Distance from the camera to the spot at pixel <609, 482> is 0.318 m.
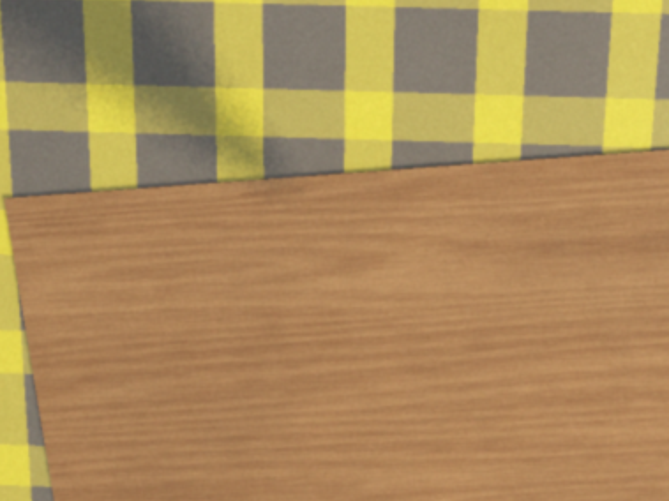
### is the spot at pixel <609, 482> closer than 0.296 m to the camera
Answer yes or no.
No

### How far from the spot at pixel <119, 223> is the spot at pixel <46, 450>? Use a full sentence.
Between the spot at pixel <46, 450> and the spot at pixel <119, 223>, the distance is 0.085 m.

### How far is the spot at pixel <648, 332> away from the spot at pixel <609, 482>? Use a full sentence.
Taking depth into account, the spot at pixel <648, 332> and the spot at pixel <609, 482> are 0.054 m apart.

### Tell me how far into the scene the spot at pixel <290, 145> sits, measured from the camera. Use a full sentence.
The camera is separated from the spot at pixel <290, 145> by 0.309 m.

